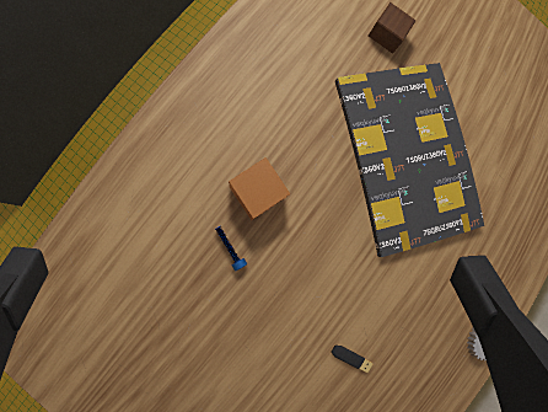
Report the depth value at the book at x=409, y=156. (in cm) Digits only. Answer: 43.9
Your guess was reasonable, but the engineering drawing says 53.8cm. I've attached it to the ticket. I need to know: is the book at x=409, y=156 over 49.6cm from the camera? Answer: Yes
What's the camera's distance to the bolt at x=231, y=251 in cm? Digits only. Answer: 50.6
